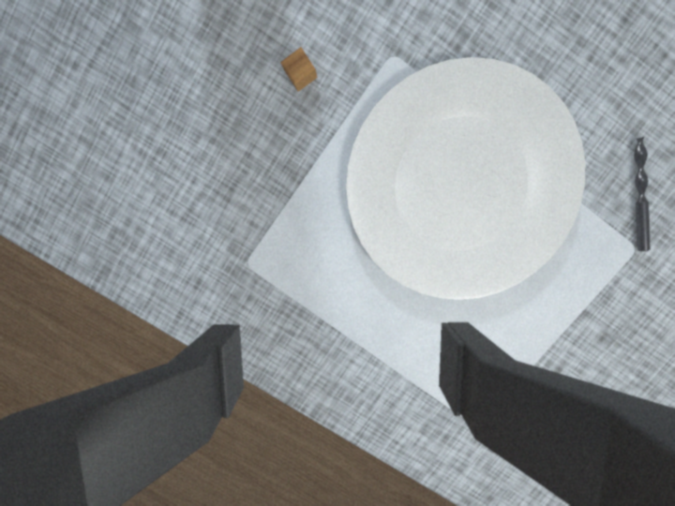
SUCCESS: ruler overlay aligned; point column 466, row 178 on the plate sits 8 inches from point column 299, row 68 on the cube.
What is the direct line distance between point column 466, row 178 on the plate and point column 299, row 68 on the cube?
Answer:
8 inches
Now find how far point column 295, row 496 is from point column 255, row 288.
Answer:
roughly 60 inches
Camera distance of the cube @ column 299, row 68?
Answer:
roughly 13 inches
